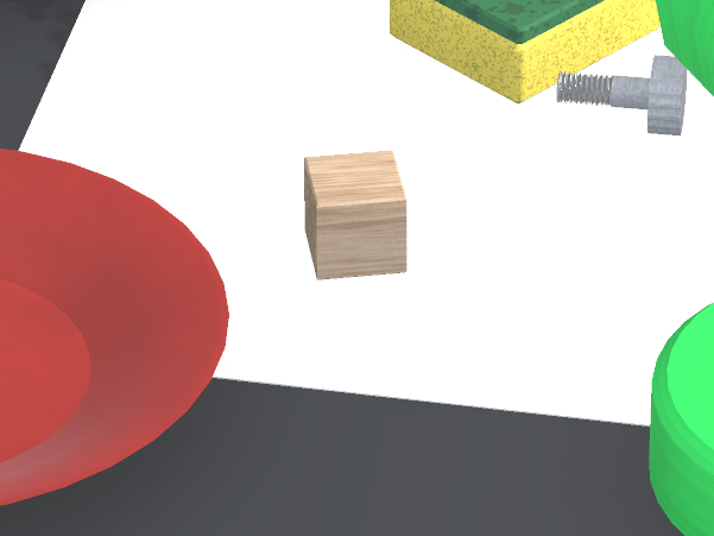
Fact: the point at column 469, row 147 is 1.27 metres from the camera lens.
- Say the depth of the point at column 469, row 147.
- That's 1.27 metres.
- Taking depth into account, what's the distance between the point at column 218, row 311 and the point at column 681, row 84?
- Straight line: 0.15 metres.
